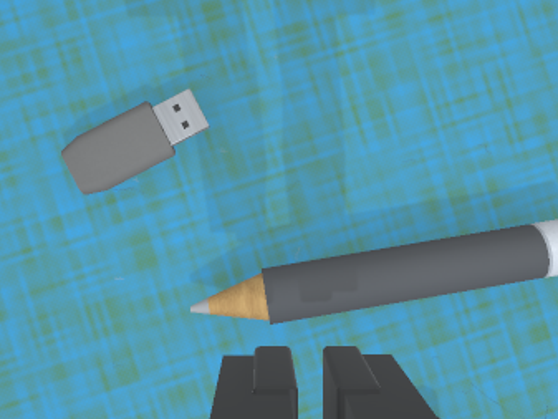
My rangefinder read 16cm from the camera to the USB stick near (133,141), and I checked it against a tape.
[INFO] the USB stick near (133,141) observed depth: 16cm.
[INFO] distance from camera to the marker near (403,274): 15.7cm.
